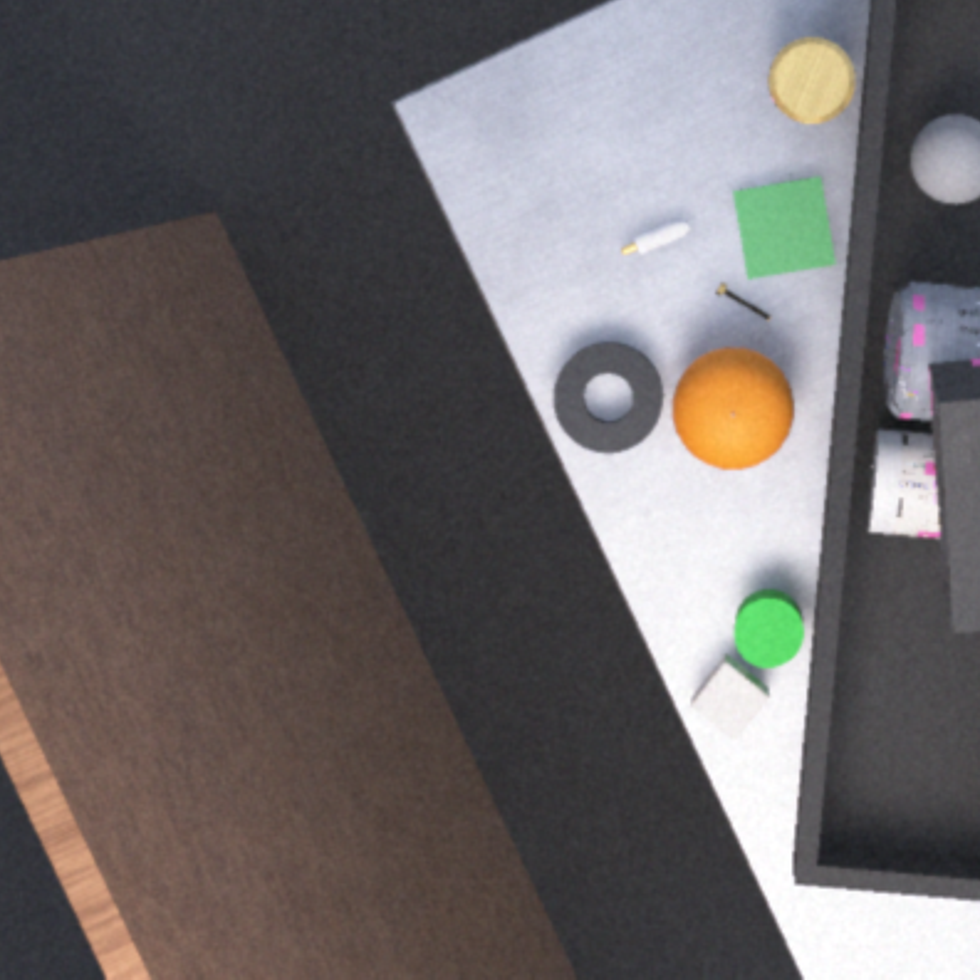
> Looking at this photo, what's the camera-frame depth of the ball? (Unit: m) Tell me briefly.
2.26 m or so.
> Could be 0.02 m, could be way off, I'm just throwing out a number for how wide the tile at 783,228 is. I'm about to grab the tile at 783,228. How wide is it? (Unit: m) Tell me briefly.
My estimate is 0.06 m.
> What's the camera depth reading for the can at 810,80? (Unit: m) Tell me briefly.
I'd estimate 2.18 m.
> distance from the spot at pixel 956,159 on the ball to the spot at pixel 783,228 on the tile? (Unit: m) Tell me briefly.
approx 0.13 m
